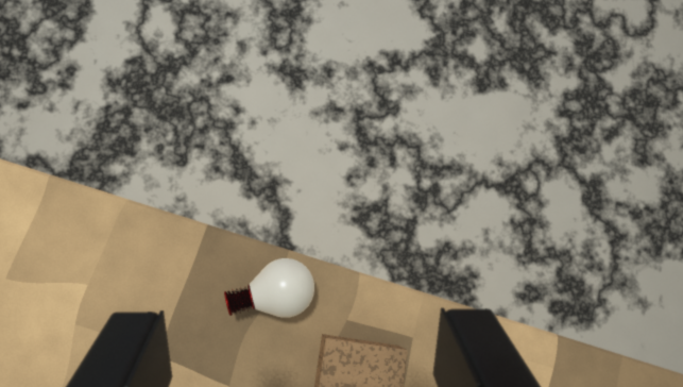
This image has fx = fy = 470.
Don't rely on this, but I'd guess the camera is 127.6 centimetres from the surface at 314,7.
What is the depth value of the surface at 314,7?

Around 109.8 centimetres.

